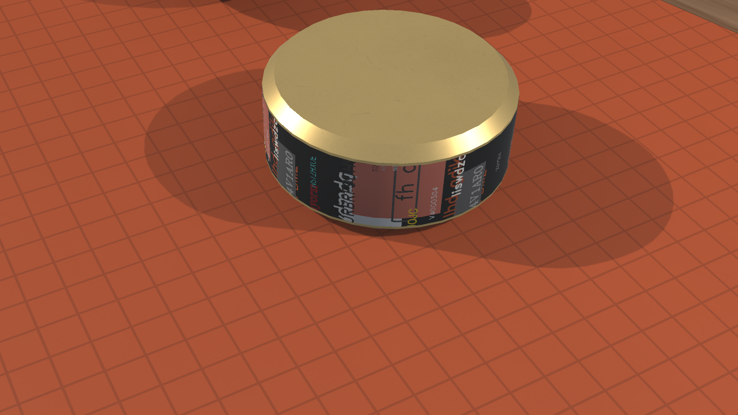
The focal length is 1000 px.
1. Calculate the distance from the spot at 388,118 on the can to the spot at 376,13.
6.1cm
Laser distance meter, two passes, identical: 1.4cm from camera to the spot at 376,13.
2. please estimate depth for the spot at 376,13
I think there's been a mix-up: it looks like 35.6cm, not 1.4cm.
